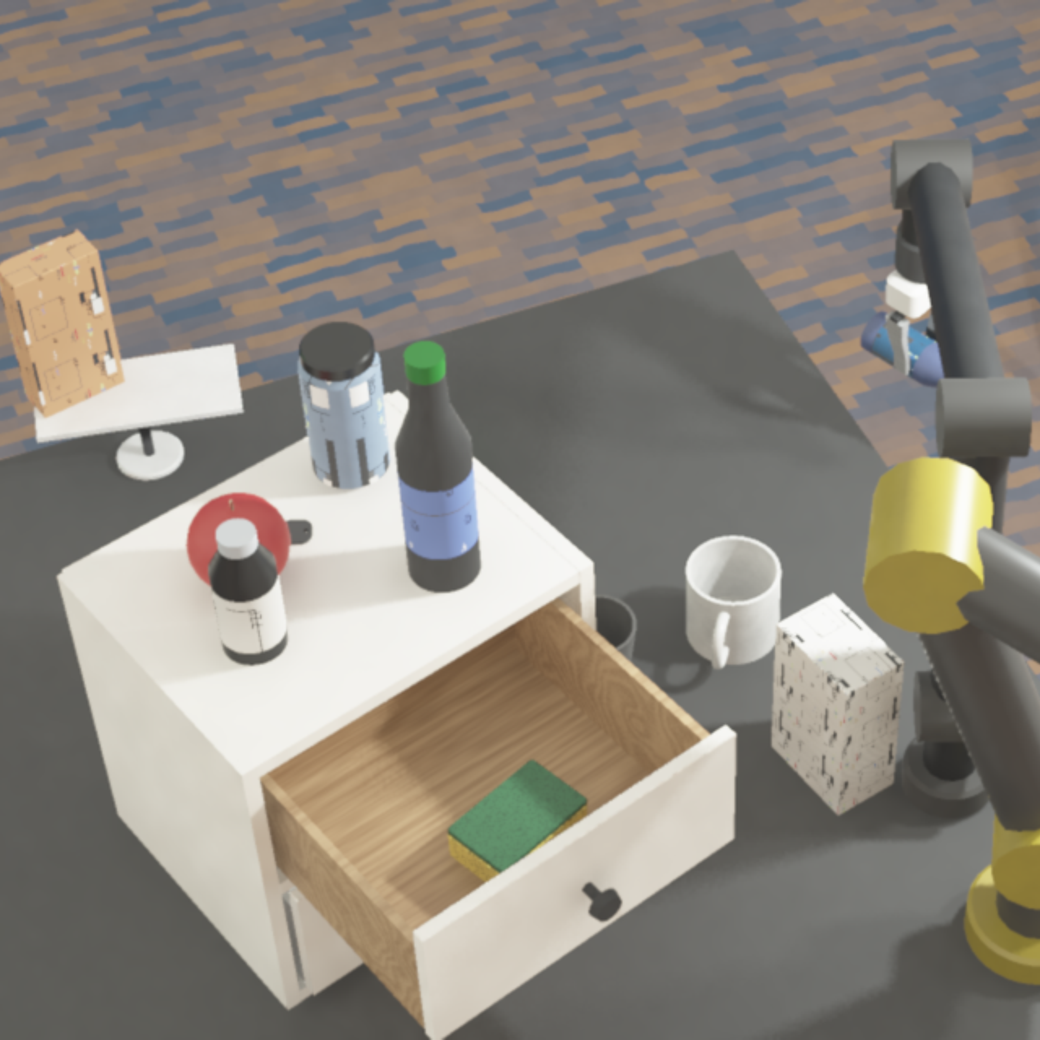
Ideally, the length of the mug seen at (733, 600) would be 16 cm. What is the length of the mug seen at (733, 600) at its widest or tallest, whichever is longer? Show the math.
Distance from the camera: about 242.6 cm
Opposite edges: (733, 537), (733, 663)
Size in the image = 663 - 537 = 126 px
Focal length: about 2570 px
Physical size = distance from the camera * size in the image / focal length = 242.6 * 126 / 2570 = 11.9 cm
